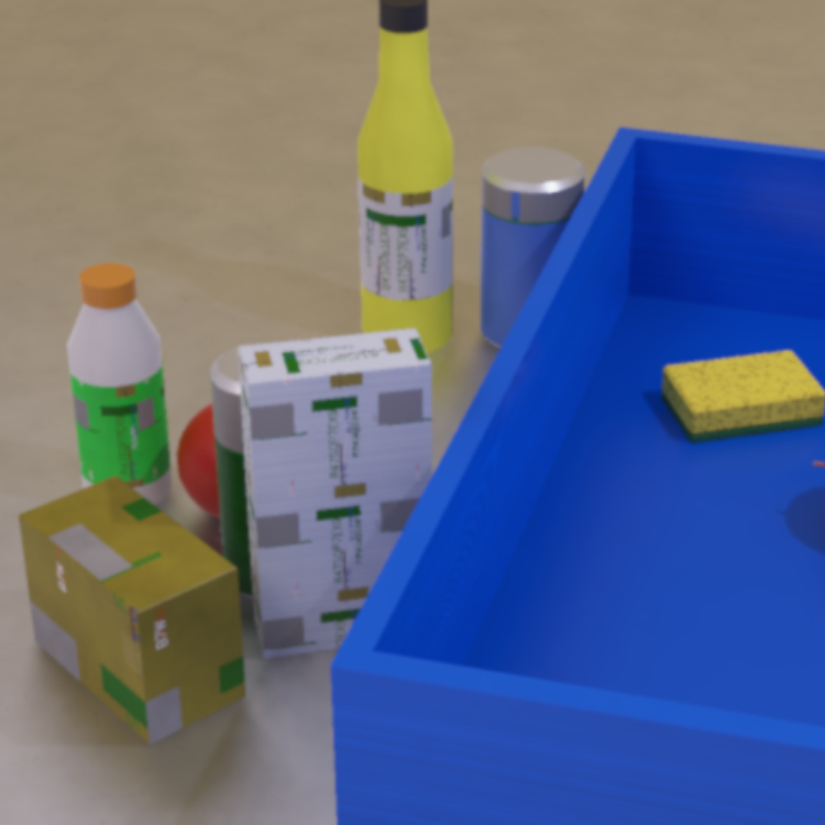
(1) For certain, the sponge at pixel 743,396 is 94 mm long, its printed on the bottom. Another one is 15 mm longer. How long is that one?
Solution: 109 mm.
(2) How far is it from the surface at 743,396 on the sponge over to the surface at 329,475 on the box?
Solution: 330 mm.
